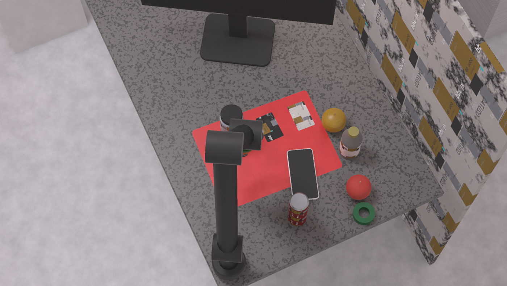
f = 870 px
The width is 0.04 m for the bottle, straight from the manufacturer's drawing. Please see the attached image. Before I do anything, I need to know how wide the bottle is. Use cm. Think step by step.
Physical span = 4.0 cm (as stated)
Answer: 4.0 cm
